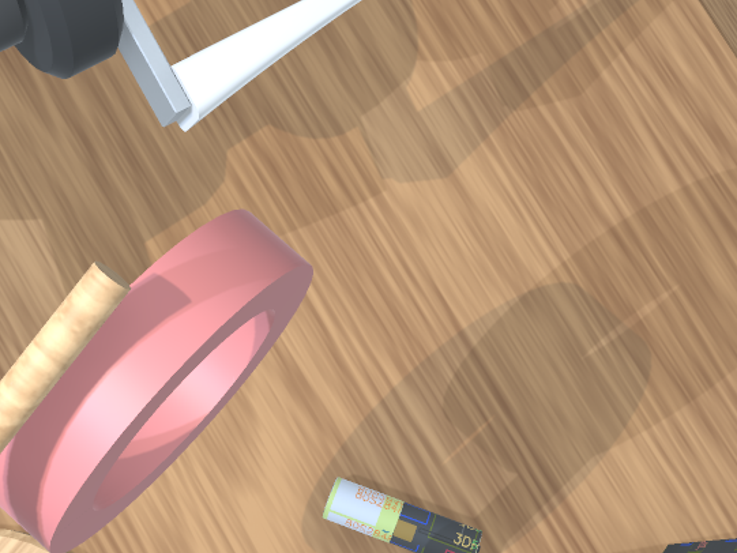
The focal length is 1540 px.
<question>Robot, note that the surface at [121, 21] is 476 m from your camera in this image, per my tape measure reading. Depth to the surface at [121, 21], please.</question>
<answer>That 476 m doesn't fit this picture. I'd estimate 476 millimetres.</answer>
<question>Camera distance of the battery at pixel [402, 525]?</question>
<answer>631 millimetres</answer>
